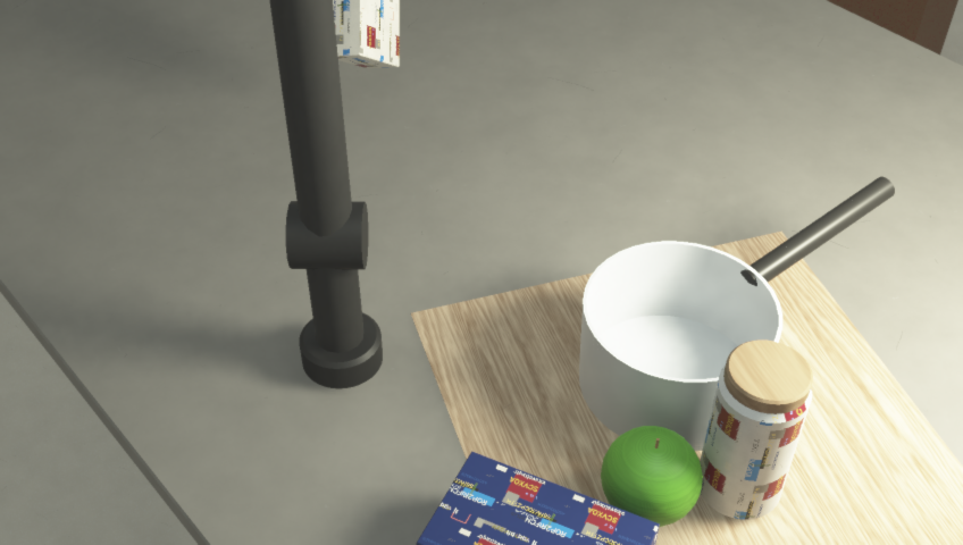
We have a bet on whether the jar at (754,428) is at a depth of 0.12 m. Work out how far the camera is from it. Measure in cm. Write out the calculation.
Physical size ~ 6.8 cm
Opposite edges: (709, 417), (798, 442)
Apparent size = sqrt((798 - 709)**2 + (442 - 417)**2) = 92 px
Focal length ~ 1130 px
Distance from the camera = focal length * physical size / apparent size = 1130 * 6.8 / 92 = 83.5 cm
